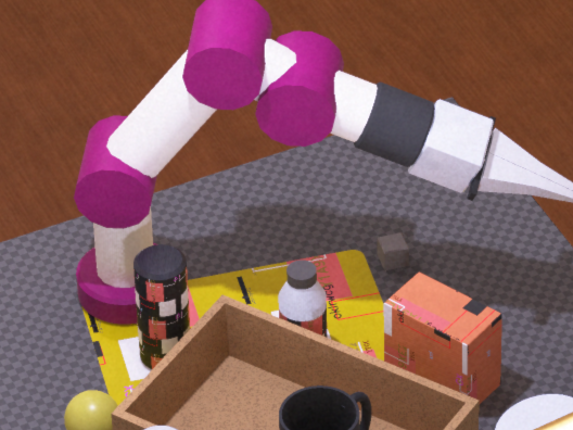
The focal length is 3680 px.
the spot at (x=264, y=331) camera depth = 372 cm
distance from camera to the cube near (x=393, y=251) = 385 cm
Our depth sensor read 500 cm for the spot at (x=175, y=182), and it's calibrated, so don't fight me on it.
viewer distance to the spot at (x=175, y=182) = 500 cm
